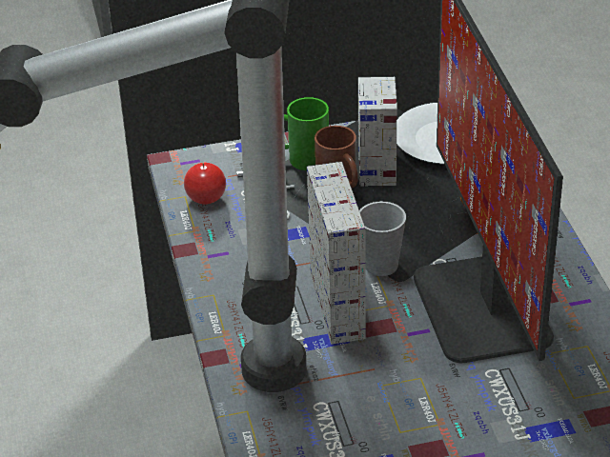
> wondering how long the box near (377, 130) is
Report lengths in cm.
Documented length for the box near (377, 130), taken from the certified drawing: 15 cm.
15 cm.
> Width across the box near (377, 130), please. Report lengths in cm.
~5 cm.
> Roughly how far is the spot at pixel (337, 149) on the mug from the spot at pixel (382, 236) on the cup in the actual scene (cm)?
~20 cm.
